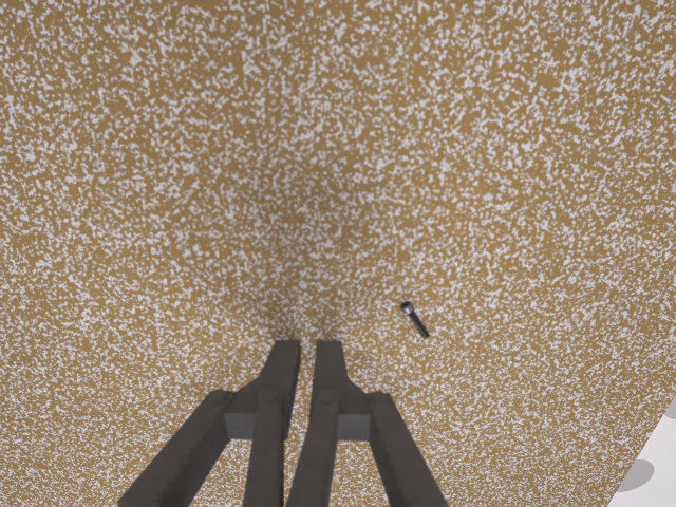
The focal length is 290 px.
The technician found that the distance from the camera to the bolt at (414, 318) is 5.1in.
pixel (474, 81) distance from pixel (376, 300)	3.5in.
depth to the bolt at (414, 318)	5.1in.
